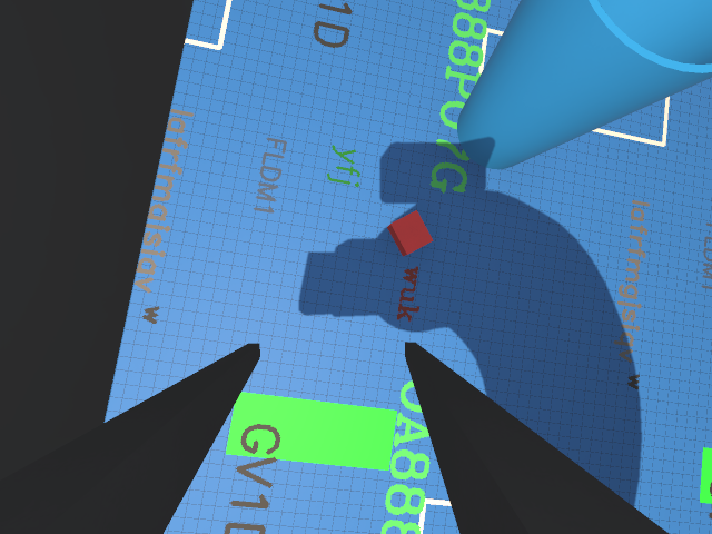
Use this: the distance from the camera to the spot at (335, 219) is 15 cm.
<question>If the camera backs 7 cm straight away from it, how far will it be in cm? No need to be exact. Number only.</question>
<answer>22</answer>
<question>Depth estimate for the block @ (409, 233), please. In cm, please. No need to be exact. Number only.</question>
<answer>14</answer>
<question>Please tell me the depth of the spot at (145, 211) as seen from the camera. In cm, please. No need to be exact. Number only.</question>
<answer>44</answer>
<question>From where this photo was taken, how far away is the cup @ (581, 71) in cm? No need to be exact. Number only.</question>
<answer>8</answer>
